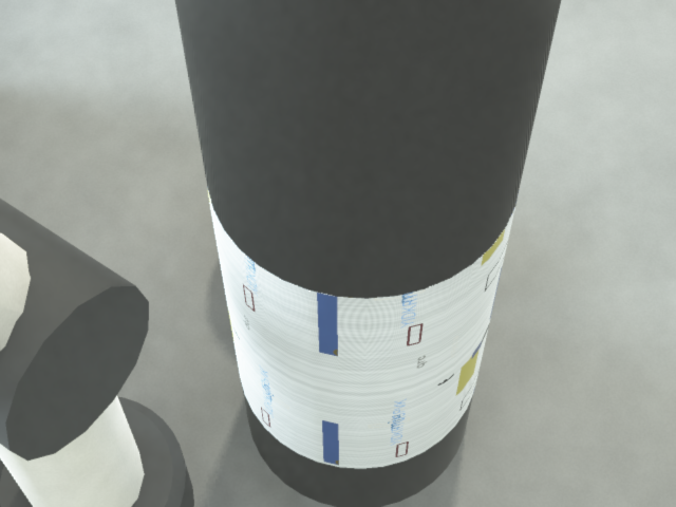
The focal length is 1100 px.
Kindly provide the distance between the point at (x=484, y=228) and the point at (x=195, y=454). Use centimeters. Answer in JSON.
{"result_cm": 19}
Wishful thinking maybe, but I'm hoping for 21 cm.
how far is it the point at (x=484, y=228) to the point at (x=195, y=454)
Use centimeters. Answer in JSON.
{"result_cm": 19}
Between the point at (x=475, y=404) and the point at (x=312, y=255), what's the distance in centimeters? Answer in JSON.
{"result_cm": 19}
